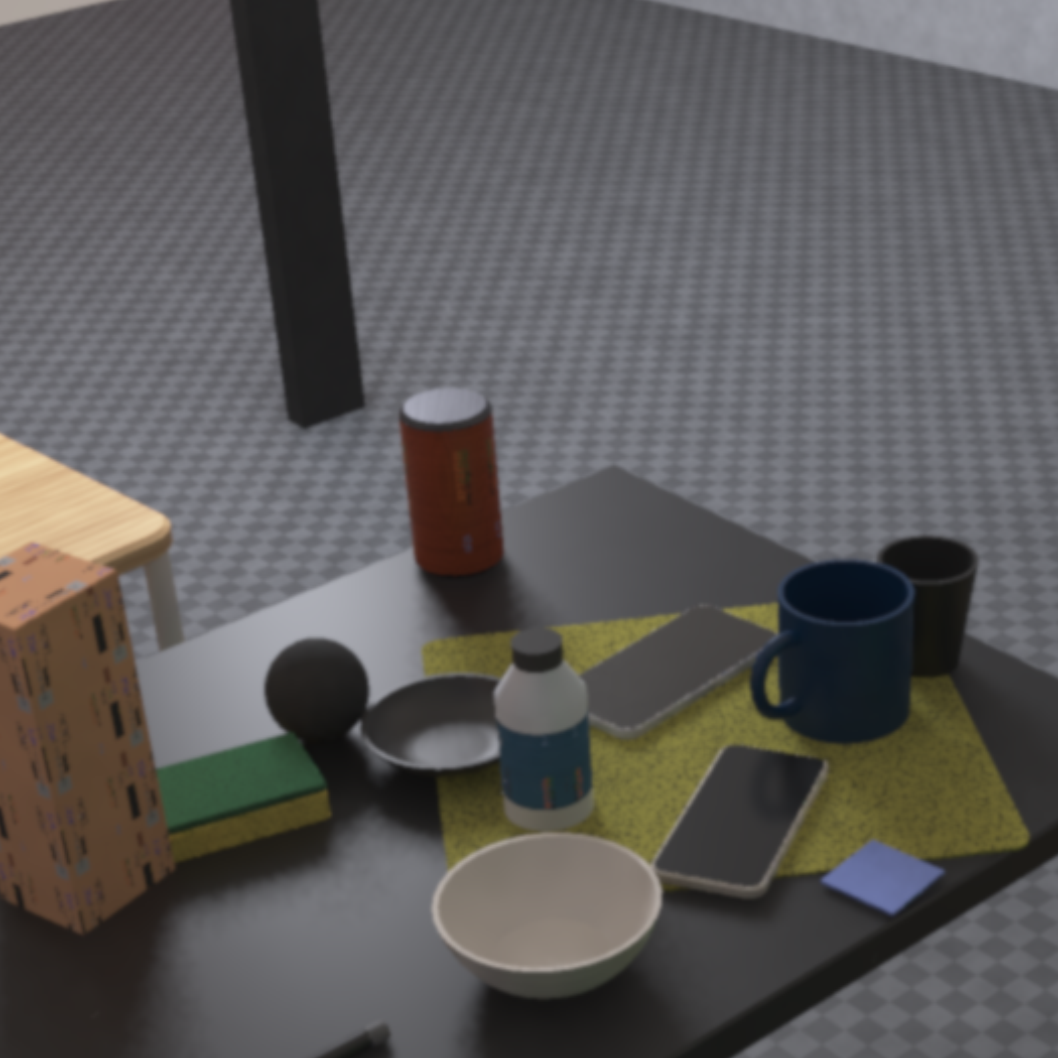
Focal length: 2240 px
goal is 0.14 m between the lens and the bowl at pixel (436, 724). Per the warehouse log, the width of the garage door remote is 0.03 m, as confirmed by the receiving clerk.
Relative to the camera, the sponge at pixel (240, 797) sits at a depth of 1.34 m.
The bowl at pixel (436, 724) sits 1.44 m from the camera.
